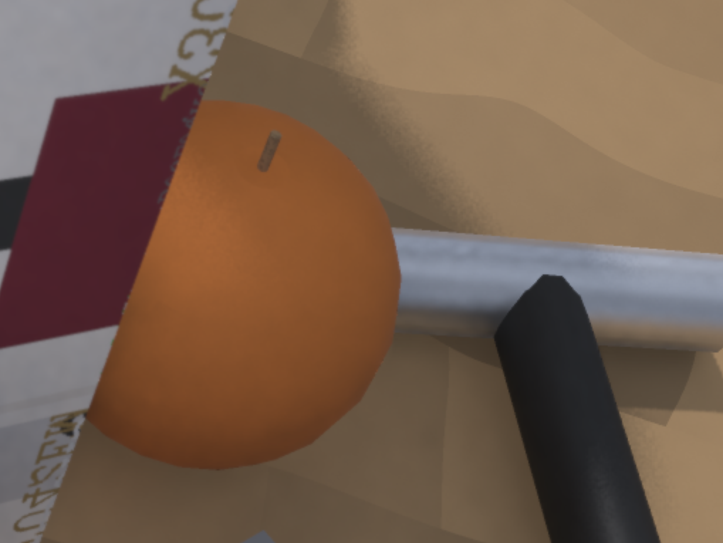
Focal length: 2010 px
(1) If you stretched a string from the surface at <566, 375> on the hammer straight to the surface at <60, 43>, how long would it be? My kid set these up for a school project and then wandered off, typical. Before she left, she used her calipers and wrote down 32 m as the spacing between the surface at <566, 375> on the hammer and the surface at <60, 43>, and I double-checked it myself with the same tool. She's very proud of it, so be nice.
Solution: I think there's been a mix-up: it looks like 0.228 m, not 32 m.
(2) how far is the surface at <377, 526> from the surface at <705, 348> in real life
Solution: 0.115 m
